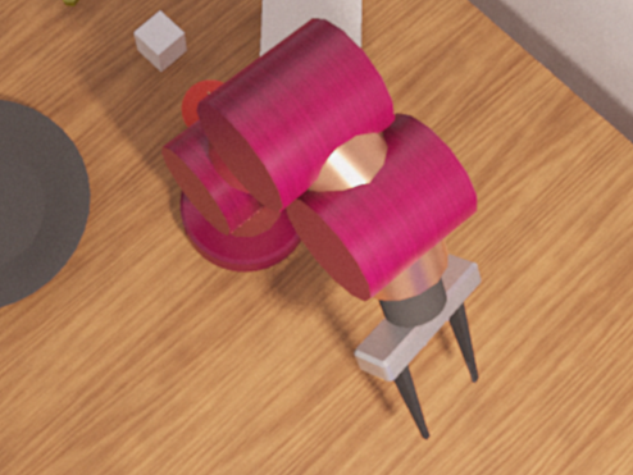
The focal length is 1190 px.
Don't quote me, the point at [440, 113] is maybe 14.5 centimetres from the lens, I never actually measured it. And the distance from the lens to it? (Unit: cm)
139.6
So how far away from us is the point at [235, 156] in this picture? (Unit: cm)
96.4
